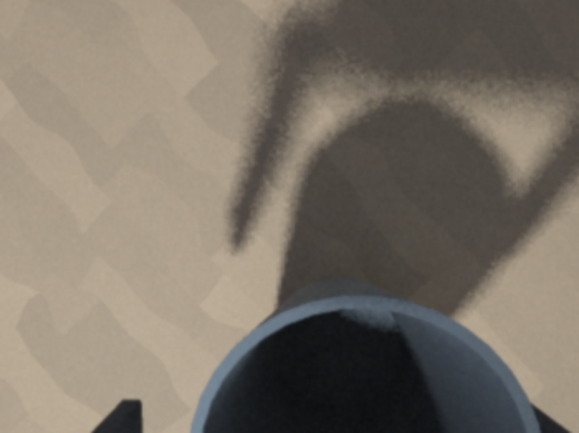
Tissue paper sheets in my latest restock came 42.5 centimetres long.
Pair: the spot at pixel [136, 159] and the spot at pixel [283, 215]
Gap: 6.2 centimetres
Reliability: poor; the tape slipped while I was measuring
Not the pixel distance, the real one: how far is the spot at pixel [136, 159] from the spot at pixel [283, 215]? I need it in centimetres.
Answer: ~6.9 centimetres
